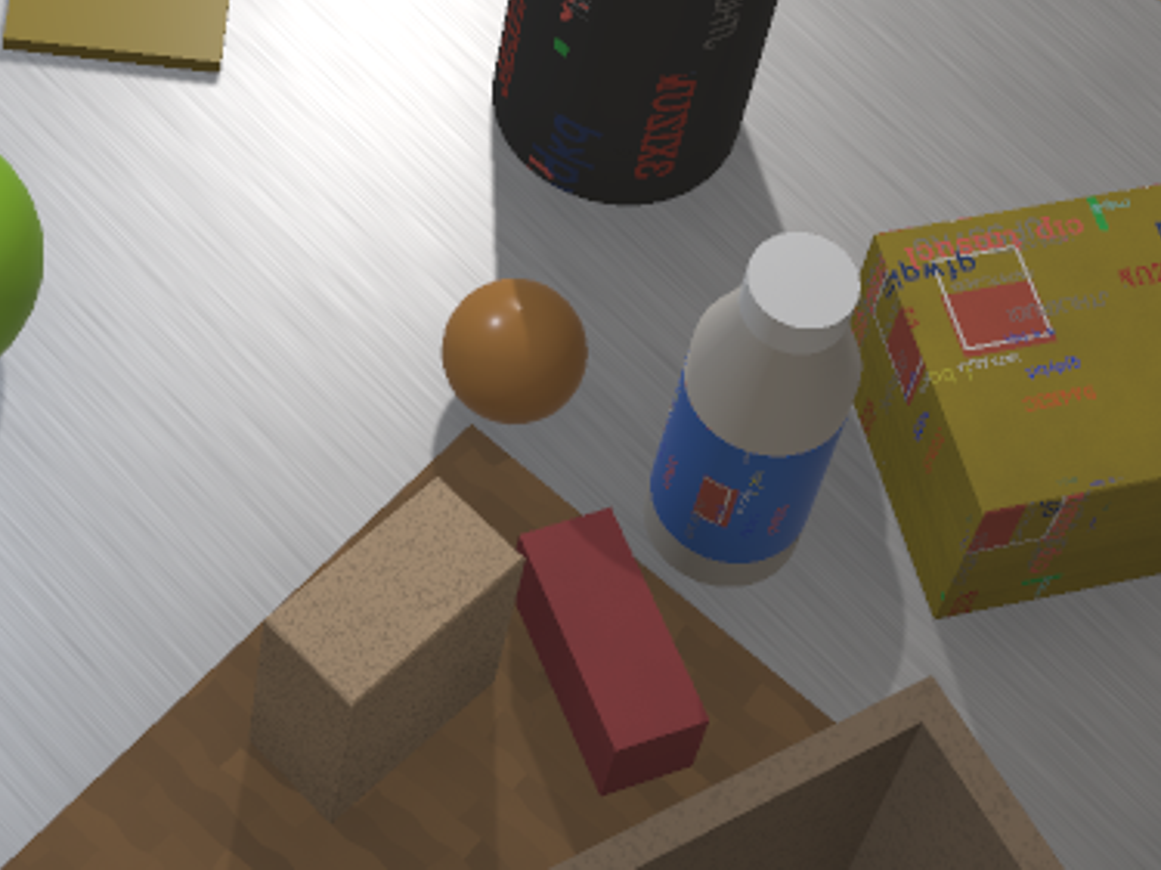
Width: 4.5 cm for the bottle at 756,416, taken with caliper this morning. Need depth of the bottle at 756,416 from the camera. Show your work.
Actual size = 4.5 cm (given)
Edge pixels: (678, 381), (837, 434)
Size in the image = sqrt((837 - 678)**2 + (434 - 381)**2) = 168 px
Focal length ~ 3490 px
Distance from the camera = focal length * actual size / size in the image = 3490 * 4.5 / 168 = 93.5 cm
